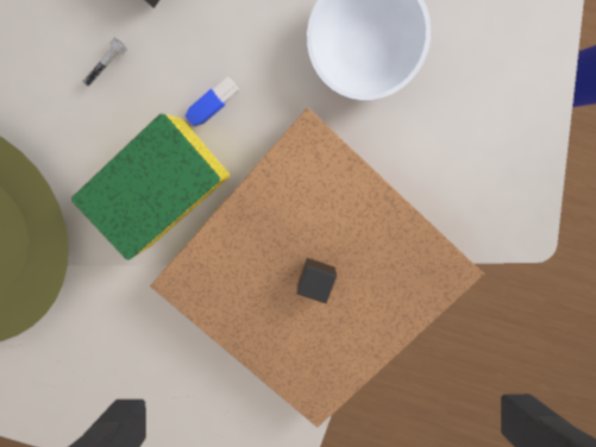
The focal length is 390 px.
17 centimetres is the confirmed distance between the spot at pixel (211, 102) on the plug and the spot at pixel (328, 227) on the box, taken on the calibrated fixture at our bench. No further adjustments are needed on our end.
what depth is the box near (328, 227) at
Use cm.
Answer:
38.1 centimetres.
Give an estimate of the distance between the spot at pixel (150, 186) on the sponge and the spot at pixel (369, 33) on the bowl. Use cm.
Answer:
25.6 centimetres.
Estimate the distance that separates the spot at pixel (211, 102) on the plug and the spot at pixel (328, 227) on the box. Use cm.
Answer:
17 centimetres.
